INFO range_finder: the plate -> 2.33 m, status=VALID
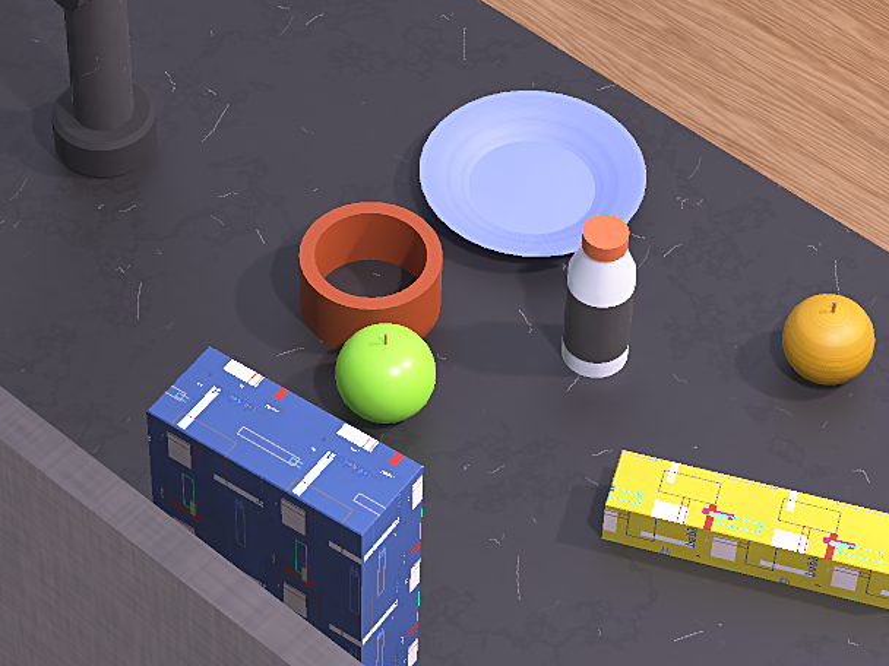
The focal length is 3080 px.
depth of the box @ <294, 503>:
1.84 m
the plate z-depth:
2.33 m
